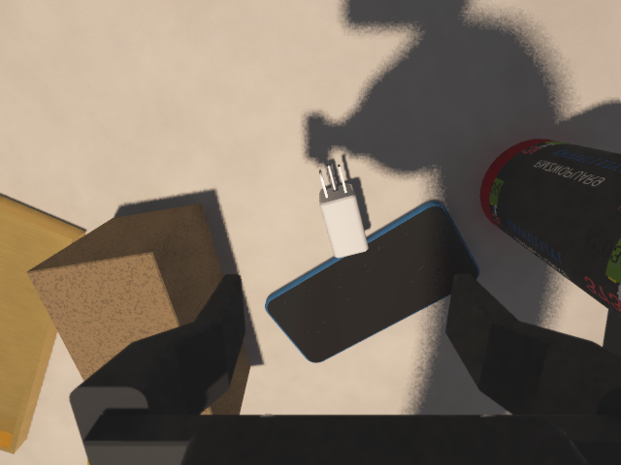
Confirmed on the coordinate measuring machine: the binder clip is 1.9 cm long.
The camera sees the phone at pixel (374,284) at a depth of 28 cm.
